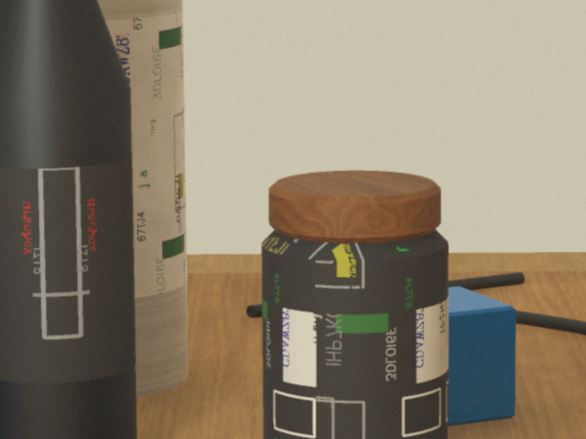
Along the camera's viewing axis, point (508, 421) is 1133 mm out.
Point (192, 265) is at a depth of 5573 mm.
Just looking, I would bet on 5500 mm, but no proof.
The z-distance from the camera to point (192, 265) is 5573 mm.
